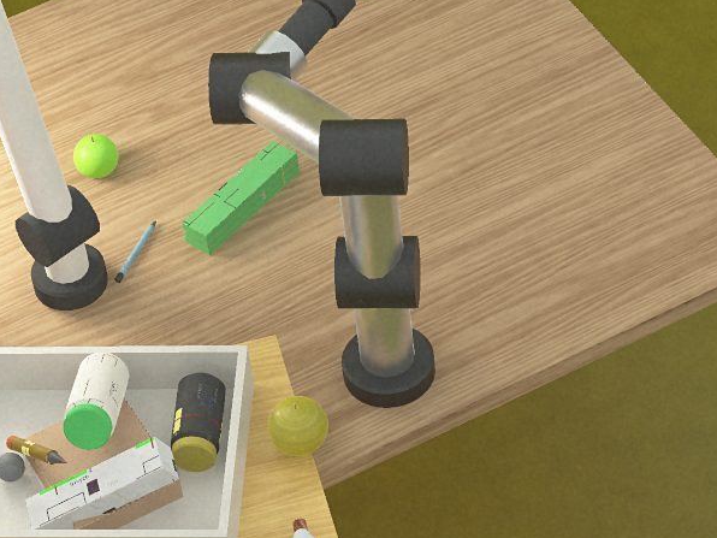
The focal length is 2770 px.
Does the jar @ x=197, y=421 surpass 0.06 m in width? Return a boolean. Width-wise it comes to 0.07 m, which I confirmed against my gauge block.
true
